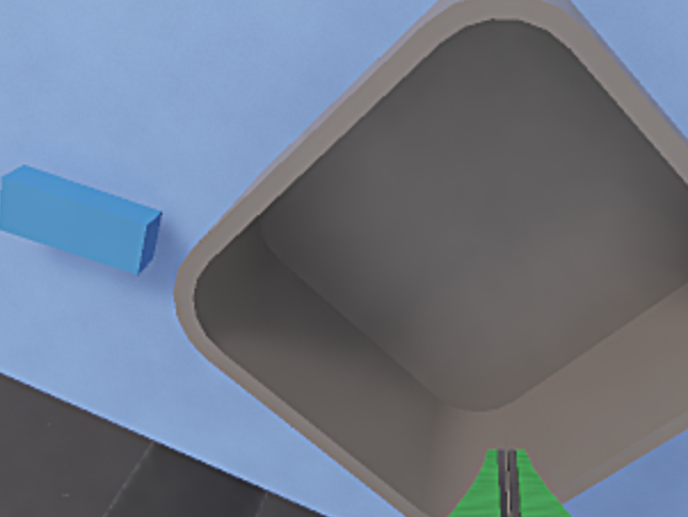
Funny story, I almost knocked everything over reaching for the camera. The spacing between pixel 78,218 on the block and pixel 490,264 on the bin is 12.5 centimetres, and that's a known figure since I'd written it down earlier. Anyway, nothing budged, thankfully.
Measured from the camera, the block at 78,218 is 22 centimetres away.
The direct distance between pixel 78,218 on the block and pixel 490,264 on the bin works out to 12.5 centimetres.
